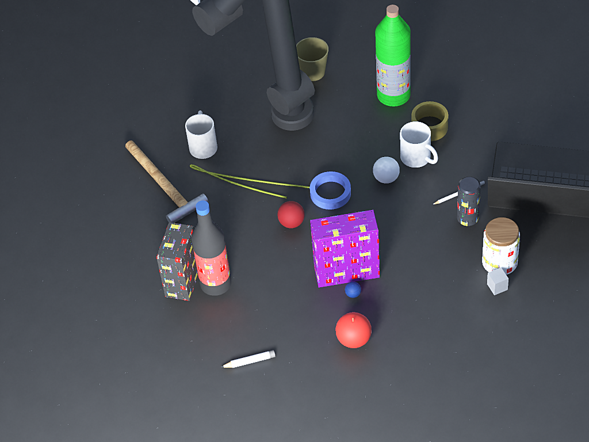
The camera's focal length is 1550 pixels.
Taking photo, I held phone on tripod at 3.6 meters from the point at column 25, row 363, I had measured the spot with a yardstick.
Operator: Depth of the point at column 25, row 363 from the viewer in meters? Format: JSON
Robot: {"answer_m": 3.6}
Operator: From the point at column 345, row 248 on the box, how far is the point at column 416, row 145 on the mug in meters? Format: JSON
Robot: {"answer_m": 0.39}
